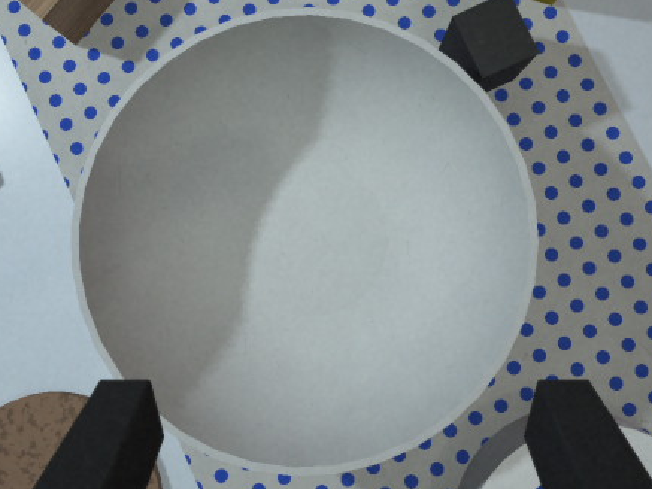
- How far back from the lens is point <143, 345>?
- 21.5 centimetres or so.
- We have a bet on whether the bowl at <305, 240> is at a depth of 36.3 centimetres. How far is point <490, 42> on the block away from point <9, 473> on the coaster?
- ~28.1 centimetres
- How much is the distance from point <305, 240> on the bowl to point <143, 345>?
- roughly 8 centimetres
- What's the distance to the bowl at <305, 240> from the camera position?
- I'd estimate 24.3 centimetres.
